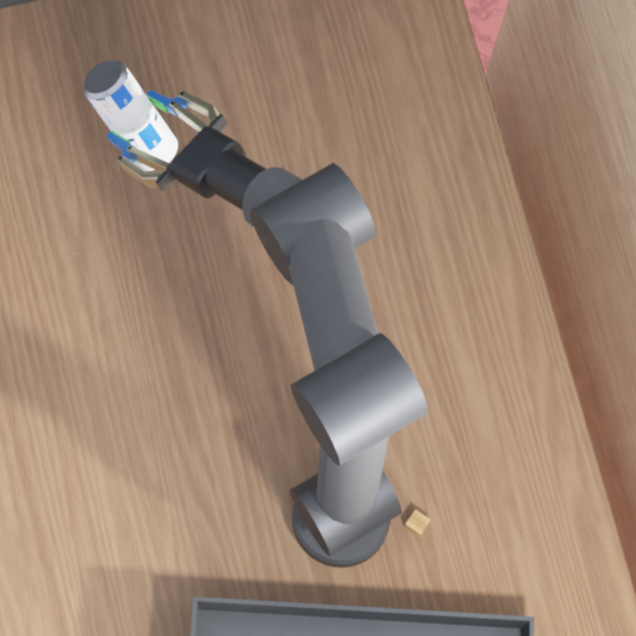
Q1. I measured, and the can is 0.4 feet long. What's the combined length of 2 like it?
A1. 0.8 feet

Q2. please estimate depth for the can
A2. about 6.7 feet

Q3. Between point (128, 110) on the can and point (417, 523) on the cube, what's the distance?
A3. about 1.8 feet

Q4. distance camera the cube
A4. about 7.2 feet

